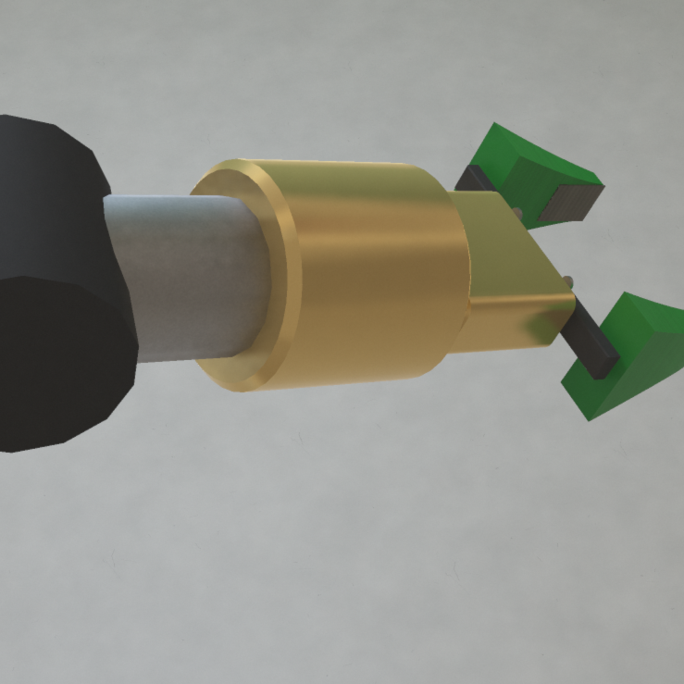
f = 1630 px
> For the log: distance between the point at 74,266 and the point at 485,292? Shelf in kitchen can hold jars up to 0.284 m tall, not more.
0.154 m
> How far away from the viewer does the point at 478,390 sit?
1.63 m
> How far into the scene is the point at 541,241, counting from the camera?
1.786 m
